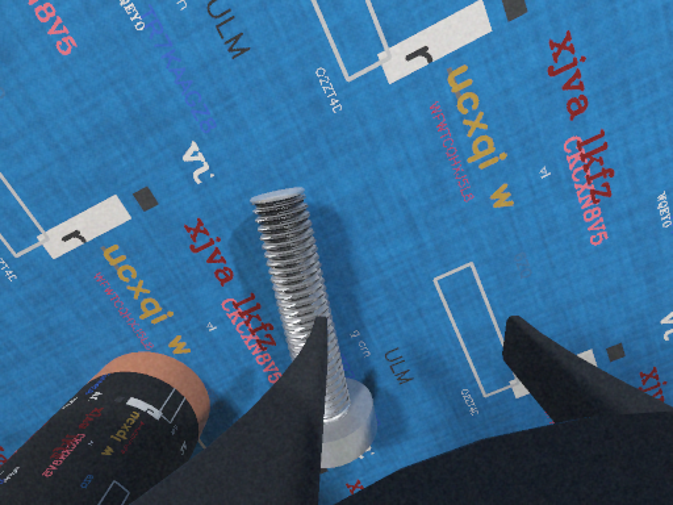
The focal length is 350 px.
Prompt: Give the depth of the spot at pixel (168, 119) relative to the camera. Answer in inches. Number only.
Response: 5.3

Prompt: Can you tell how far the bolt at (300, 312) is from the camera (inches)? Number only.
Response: 5

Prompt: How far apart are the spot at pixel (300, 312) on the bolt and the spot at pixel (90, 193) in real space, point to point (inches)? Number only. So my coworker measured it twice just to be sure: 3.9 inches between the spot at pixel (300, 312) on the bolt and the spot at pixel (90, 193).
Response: 3.9

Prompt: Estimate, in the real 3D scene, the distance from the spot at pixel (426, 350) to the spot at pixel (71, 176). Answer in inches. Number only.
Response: 6.6

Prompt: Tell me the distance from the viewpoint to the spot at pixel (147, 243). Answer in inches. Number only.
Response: 5.9

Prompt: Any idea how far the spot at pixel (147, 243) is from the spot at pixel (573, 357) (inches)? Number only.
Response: 6

